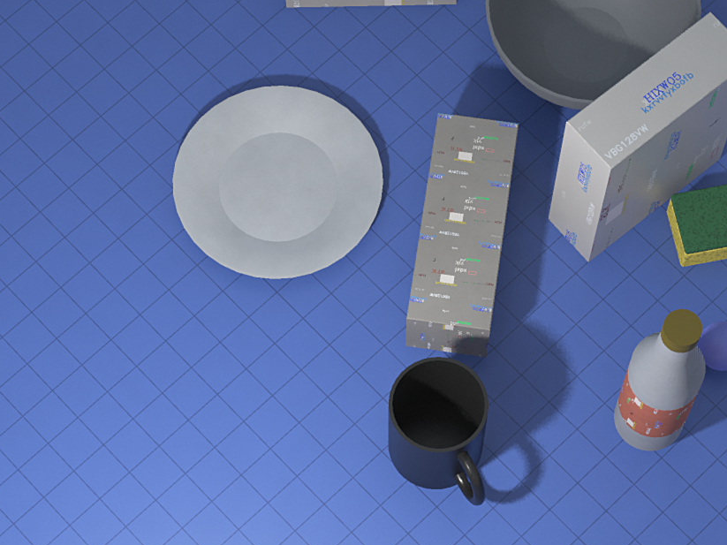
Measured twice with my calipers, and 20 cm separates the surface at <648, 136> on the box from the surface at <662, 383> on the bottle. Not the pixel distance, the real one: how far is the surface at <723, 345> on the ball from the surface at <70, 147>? 61 cm
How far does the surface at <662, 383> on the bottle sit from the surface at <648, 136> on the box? 20 cm, going by the figure you gave.
